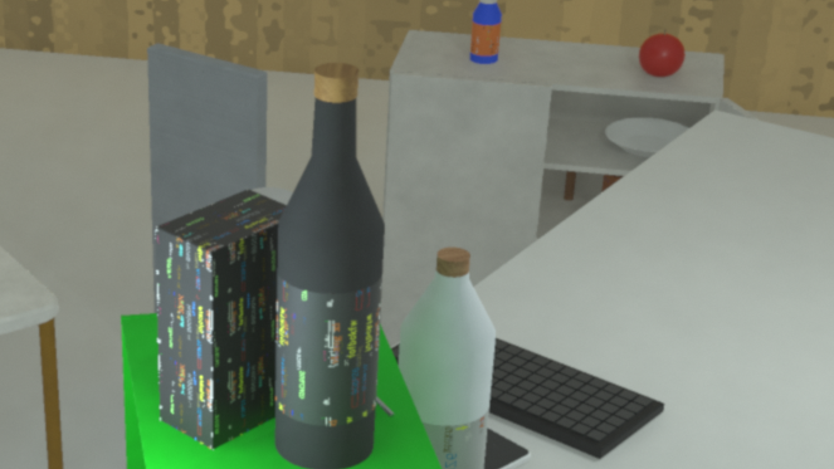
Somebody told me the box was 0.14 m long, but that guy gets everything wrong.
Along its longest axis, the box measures 0.19 m.
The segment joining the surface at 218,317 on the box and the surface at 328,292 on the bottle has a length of 0.09 m.
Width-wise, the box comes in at 0.09 m.
